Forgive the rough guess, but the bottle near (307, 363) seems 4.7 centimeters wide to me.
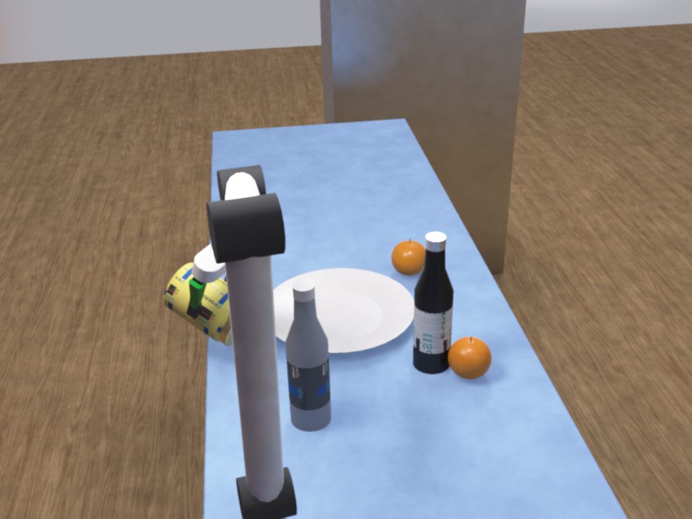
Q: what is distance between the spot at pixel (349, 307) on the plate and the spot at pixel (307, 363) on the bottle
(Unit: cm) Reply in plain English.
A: I get 34.4 cm.
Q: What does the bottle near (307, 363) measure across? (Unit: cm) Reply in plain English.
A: About 5.8 cm.
